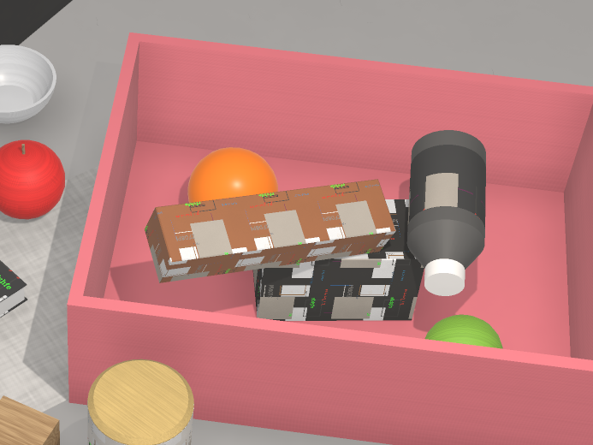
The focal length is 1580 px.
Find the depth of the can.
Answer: Approximately 107.1 centimeters.
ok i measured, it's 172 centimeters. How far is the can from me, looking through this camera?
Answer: 172 centimeters.
